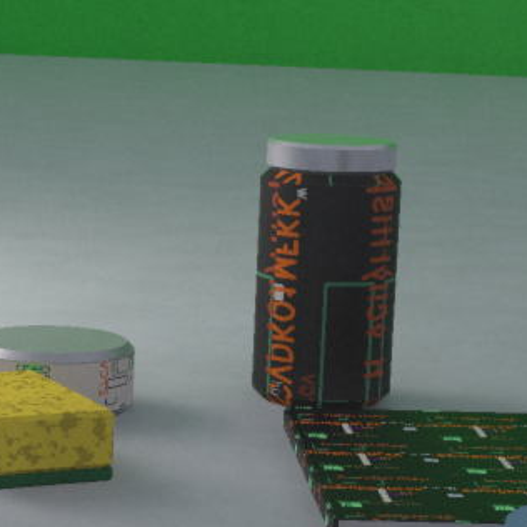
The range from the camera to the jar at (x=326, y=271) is 43.6 inches.
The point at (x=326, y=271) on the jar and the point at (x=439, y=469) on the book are 6.7 inches apart.
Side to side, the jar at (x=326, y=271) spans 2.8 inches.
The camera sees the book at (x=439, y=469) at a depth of 38.6 inches.
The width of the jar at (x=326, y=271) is 2.8 inches.
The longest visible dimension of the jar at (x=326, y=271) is 5.5 inches.
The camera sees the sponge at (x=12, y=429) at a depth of 37.8 inches.
